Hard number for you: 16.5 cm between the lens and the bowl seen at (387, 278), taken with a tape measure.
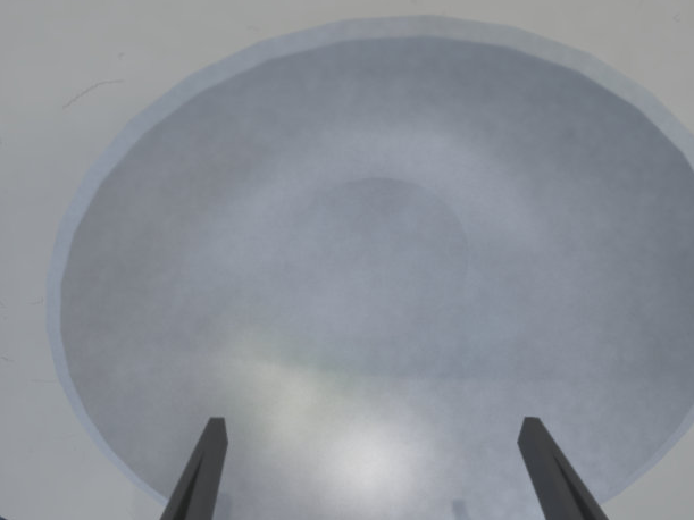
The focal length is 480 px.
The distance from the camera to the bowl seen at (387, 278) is 16.5 cm.
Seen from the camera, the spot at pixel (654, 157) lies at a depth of 9.7 cm.
